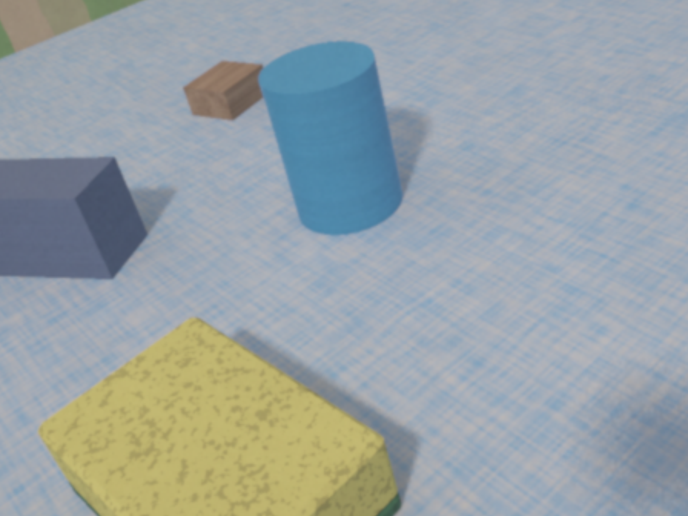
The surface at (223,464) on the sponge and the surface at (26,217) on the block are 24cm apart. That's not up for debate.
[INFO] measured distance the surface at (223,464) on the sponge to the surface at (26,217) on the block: 24cm
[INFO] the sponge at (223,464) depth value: 30.3cm
